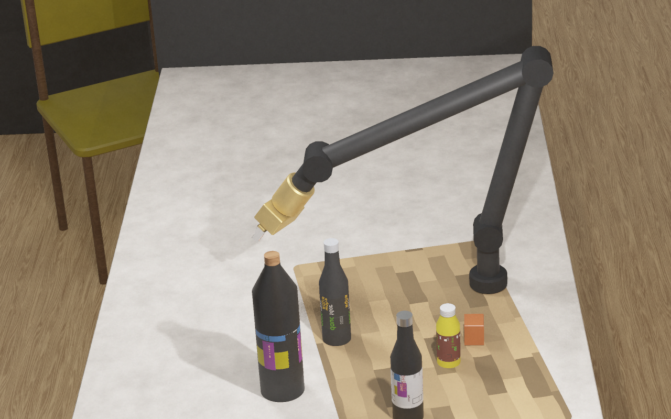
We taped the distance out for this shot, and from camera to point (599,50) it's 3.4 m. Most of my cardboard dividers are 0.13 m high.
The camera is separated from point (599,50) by 3.4 m.
